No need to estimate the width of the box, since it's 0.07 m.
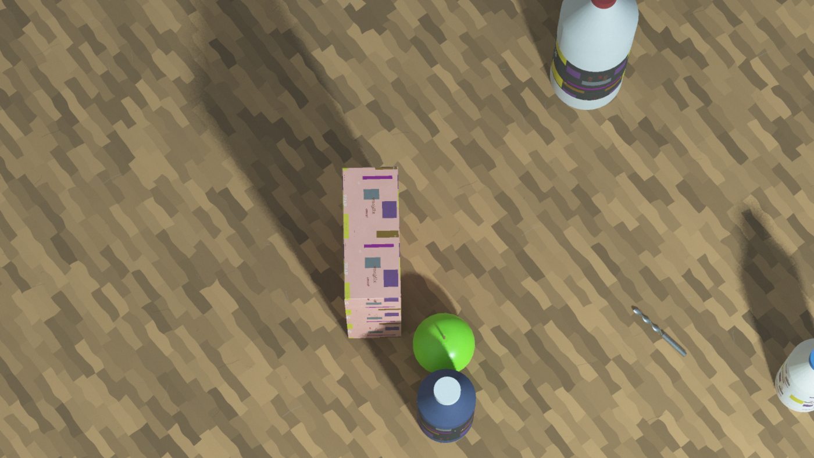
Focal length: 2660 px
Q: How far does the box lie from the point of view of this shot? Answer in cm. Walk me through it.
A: True size = 7.0 cm (your figure)
Endpoints: (344, 253), (399, 251)
Size in pixels = √((399 − 344)² + (253 − 251)²) = 55 px
Distance from the camera = focal length × true size / size in pixels = 2660 × 7.0 / 55 = 338.5 cm
